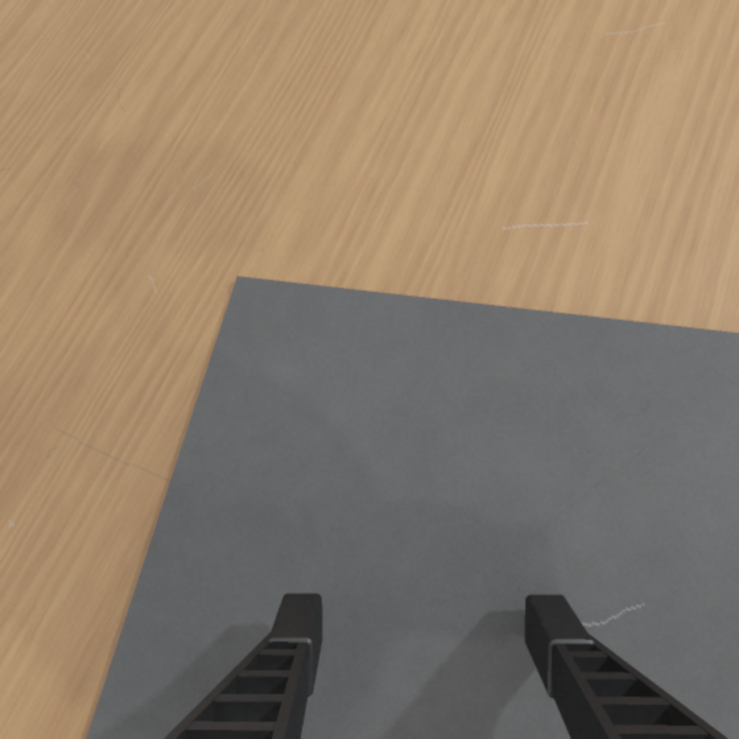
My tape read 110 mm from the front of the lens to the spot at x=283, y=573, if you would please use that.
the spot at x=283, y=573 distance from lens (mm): 110
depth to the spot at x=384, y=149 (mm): 146
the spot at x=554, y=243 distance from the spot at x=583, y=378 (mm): 33
